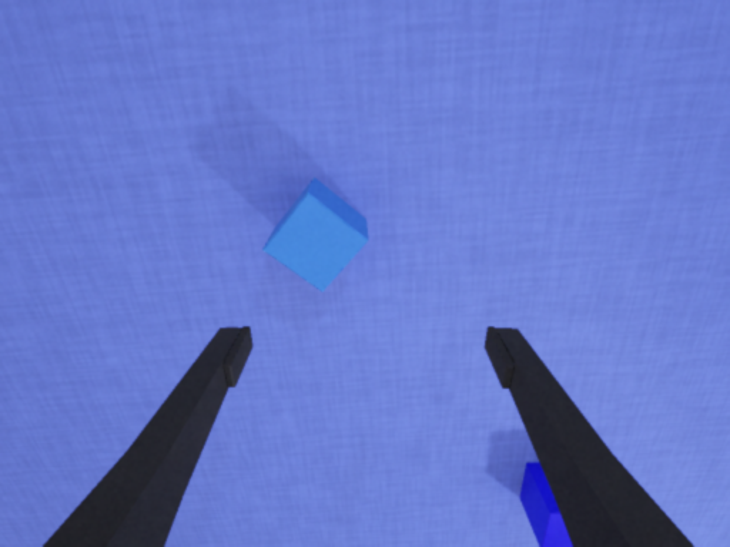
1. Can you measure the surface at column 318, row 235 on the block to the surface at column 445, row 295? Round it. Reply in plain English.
Approximately 0.09 m.
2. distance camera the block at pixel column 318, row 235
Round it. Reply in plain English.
0.17 m, roughly.
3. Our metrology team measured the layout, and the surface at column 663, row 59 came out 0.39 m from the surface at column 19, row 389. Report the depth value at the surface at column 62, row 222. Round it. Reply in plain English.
The camera is 0.2 m from the surface at column 62, row 222.
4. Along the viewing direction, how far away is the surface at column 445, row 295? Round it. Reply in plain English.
0.22 m from the camera.
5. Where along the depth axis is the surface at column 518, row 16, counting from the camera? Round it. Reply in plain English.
That's 0.17 m.
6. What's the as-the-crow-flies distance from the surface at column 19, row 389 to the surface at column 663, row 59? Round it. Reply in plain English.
According to the information above, 0.39 m.
